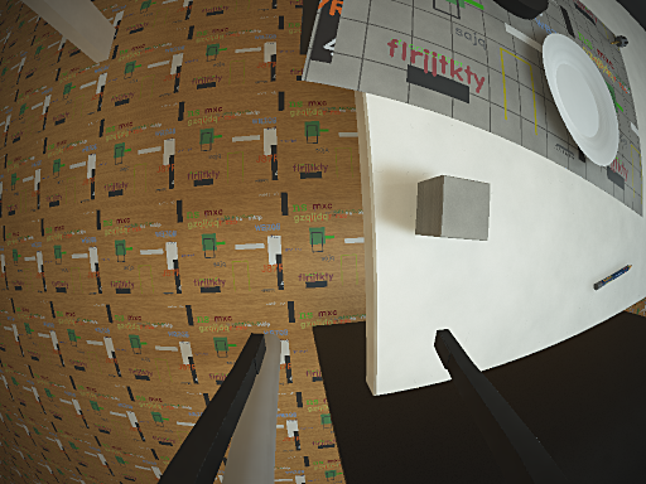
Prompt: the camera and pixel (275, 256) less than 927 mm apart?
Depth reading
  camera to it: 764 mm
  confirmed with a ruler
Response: yep

